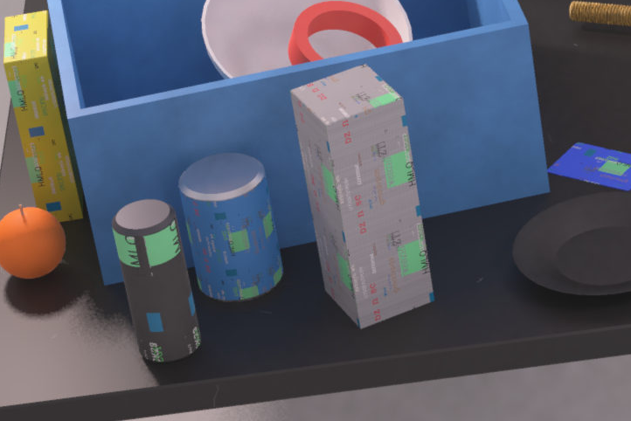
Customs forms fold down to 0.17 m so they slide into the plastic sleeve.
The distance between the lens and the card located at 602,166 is 2.73 m.
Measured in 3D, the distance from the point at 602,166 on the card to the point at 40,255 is 0.5 m.
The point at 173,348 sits 2.55 m from the camera.
